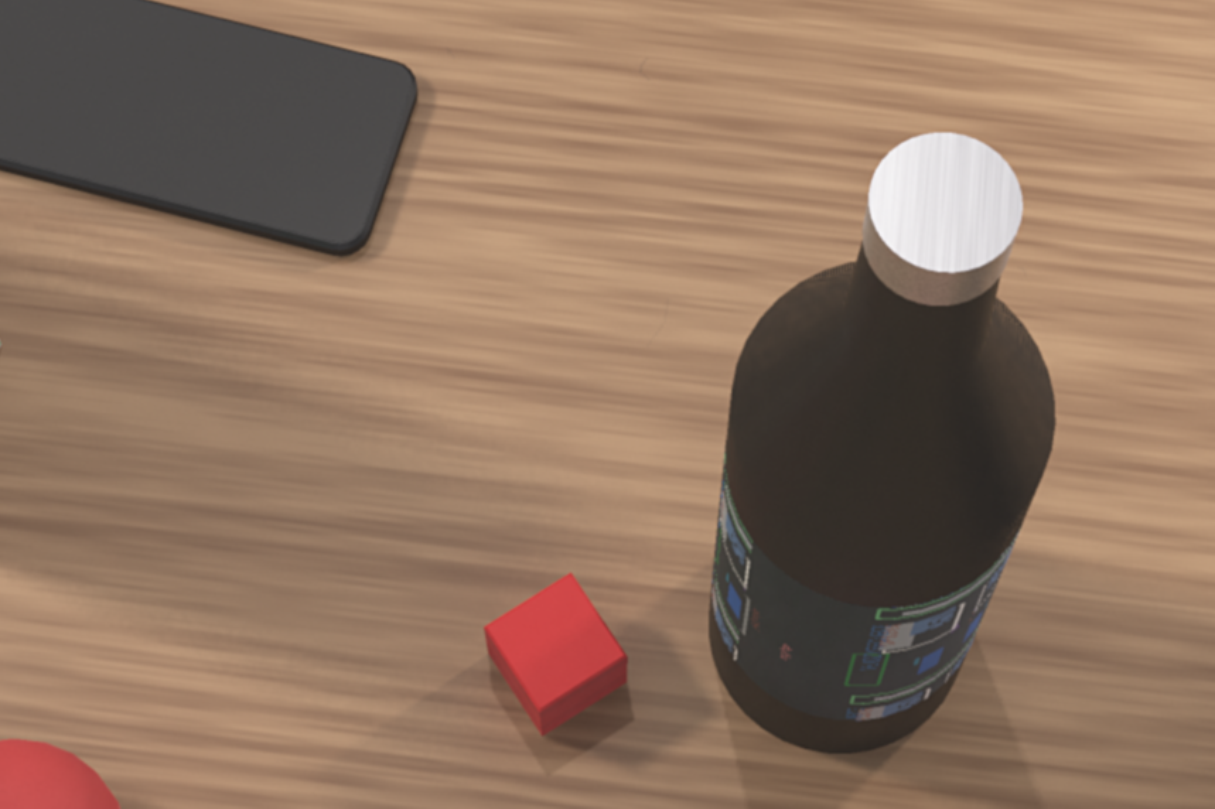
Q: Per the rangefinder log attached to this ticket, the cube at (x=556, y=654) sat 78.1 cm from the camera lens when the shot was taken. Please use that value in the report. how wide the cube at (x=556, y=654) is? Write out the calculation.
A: Distance from the camera = 78.1 cm, as given
Opposite edges: (509, 684), (604, 622)
Size in the image = sqrt((604 - 509)^2 + (684 - 622)^2) = 113 px
Focal length: about 2760 px
Real size = distance from the camera * size in the image / focal length = 78.1 * 113 / 2760 = 3.2 cm
